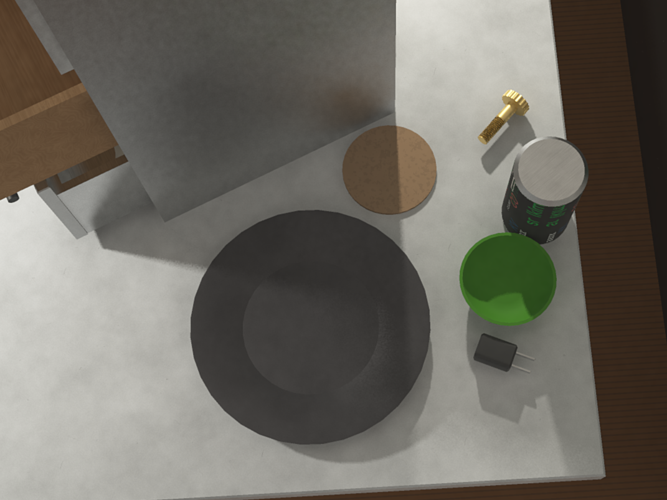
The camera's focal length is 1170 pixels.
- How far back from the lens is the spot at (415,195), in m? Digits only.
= 1.149
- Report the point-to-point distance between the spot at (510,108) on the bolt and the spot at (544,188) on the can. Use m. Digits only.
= 0.159
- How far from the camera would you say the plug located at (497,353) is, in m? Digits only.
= 1.079
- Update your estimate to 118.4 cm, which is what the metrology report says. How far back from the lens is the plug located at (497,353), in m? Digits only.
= 1.184
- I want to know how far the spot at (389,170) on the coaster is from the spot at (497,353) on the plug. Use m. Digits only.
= 0.235
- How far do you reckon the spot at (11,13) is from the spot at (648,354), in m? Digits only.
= 1.356
